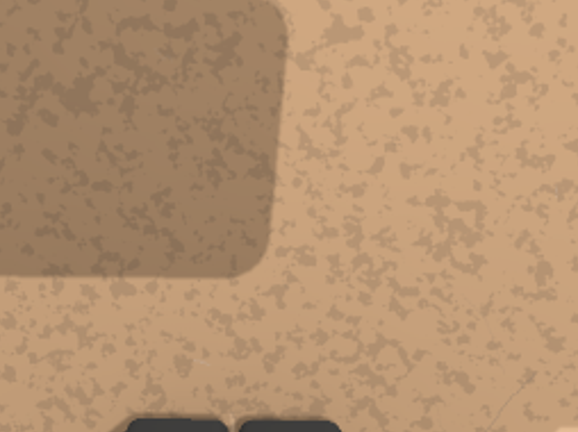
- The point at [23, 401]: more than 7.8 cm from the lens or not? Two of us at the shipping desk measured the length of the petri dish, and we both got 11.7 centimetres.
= Yes
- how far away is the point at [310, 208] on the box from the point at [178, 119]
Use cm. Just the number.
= 1.4
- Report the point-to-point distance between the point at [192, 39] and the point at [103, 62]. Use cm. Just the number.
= 0.8
